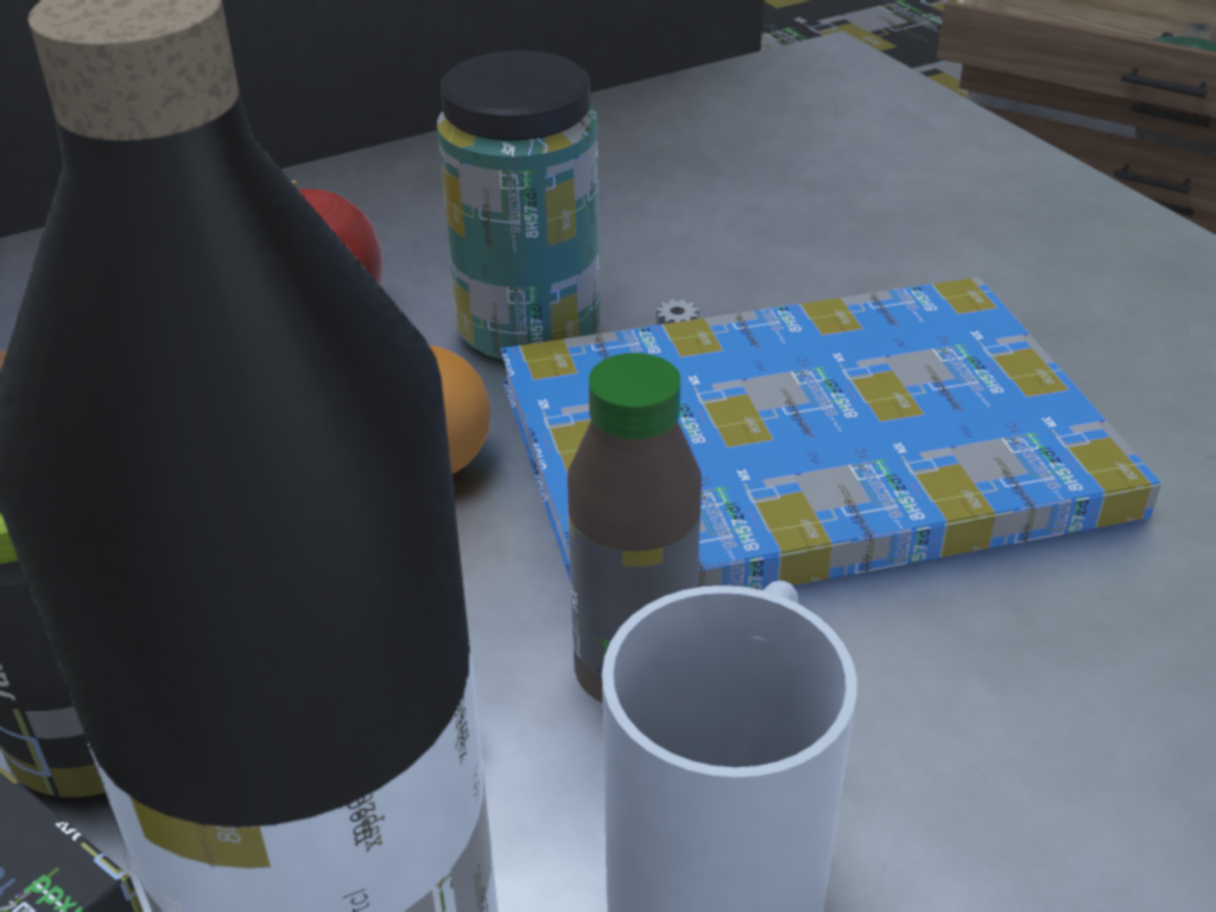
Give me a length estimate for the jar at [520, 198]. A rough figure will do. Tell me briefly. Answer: I'd put the jar at [520, 198] at 0.14 metres.
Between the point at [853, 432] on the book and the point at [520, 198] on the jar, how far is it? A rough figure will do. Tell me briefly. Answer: About 0.18 metres apart.
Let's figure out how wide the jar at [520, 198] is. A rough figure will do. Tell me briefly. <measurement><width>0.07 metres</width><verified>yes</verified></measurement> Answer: 0.07 metres
